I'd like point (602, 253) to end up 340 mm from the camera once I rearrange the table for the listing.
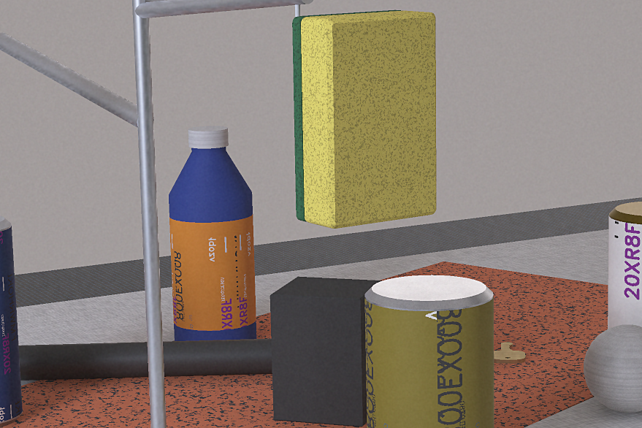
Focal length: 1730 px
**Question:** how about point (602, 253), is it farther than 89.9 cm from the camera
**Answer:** yep

